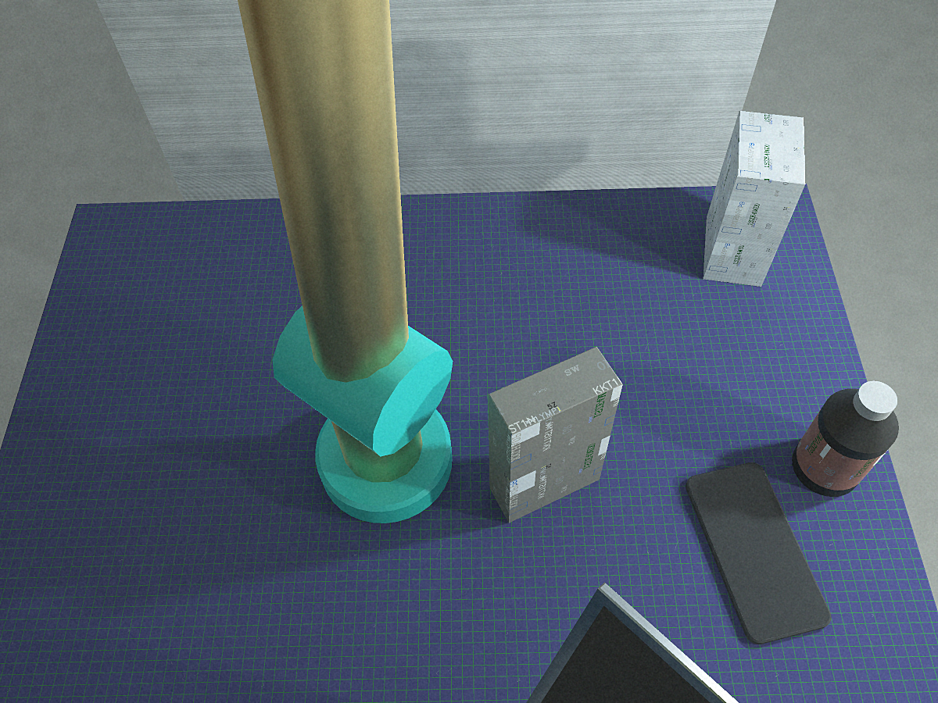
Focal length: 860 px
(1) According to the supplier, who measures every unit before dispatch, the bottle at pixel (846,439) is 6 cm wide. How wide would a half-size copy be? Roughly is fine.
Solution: 3 cm.
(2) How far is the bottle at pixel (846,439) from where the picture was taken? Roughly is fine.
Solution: 71 cm.
